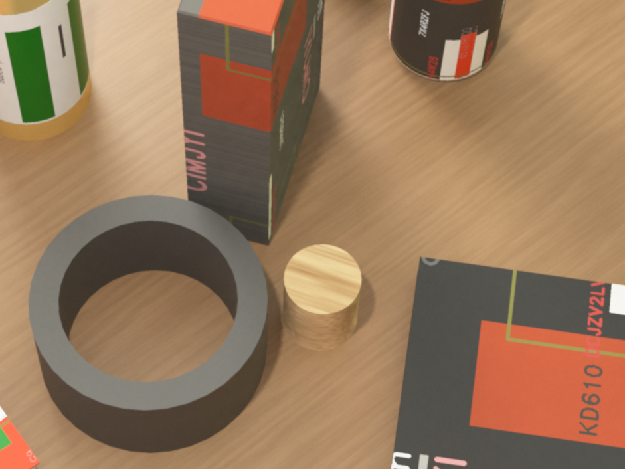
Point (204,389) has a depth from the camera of 80.5 cm.
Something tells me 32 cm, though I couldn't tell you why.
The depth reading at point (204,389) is 80.5 cm.
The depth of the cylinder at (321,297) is 83.8 cm.
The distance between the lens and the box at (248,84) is 77.3 cm.
